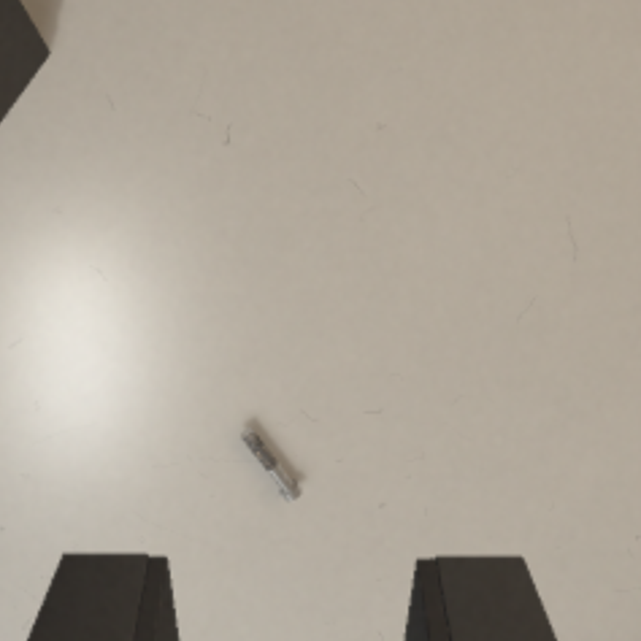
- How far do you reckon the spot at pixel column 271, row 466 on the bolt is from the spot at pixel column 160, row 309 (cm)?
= 5.3
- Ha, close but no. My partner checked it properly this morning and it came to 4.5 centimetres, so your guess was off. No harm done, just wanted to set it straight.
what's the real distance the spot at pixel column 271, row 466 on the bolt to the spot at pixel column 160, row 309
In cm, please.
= 4.5
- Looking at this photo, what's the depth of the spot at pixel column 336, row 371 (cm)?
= 17.7
